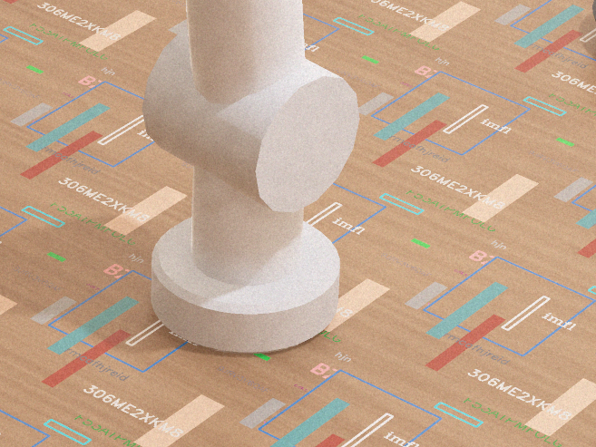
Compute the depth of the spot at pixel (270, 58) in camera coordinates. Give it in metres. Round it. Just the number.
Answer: 1.9
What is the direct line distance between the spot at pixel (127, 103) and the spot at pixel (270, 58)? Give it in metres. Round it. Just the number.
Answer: 0.3
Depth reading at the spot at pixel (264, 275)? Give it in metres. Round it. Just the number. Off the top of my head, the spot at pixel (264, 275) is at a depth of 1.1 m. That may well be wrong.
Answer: 2
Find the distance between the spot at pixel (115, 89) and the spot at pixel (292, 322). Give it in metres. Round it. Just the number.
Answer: 0.3
